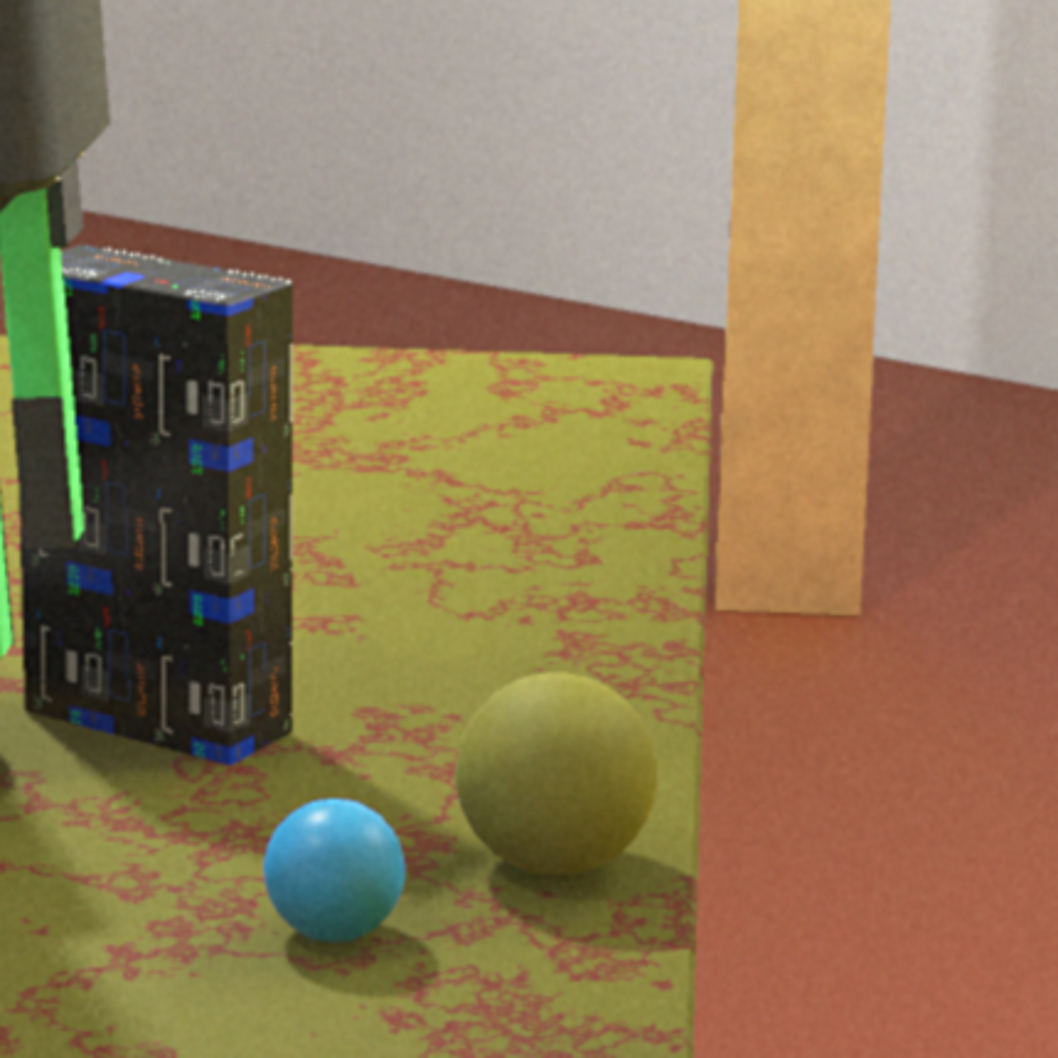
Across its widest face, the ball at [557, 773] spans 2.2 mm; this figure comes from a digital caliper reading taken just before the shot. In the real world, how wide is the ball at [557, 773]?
I think there's been a mix-up: it looks like 62 mm, not 2.2 mm.
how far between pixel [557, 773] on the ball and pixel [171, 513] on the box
Roughly 182 mm.
